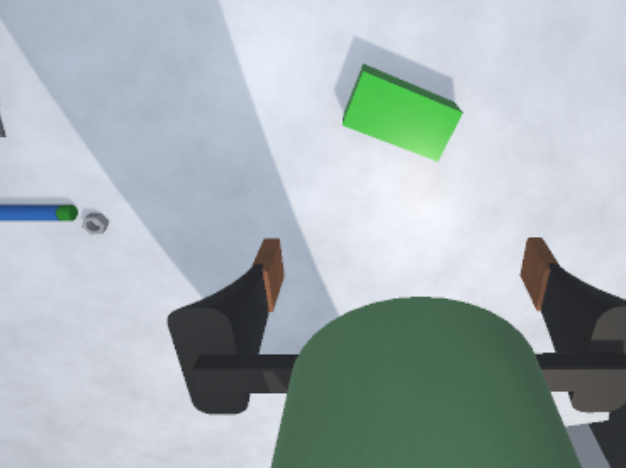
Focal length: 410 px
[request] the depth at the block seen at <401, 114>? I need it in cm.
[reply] 27.9
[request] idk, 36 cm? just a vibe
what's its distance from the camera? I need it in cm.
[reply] 27.9
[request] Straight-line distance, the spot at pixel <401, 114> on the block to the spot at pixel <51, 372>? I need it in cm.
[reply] 45.3
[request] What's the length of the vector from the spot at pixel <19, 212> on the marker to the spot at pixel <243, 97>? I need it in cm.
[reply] 20.6
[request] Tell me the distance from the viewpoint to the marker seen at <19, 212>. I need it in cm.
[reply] 37.7
